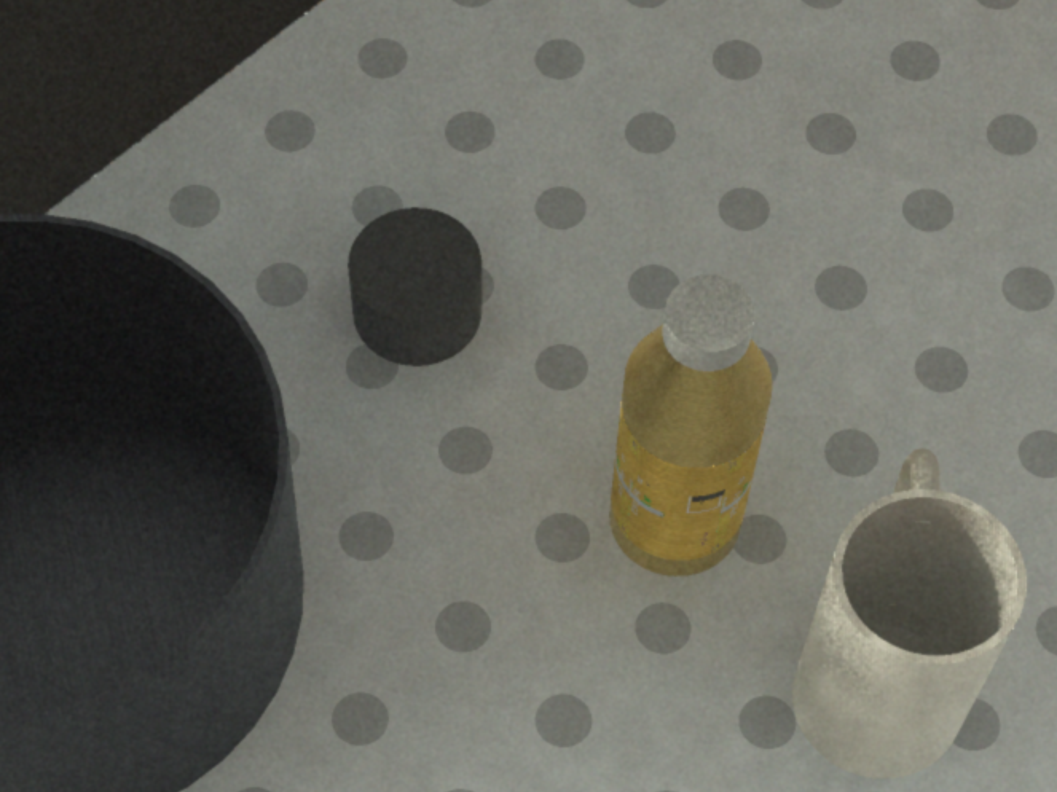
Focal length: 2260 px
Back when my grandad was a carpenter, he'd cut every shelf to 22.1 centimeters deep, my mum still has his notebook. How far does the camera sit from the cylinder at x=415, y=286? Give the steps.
Actual size ≈ 5.2 cm
Endpoints: (349, 286), (480, 286)
Size in the image = 480 - 349 = 131 px
Depth = focal length × actual size / size in the image = 2260 × 5.2 / 131 = 89.7 cm
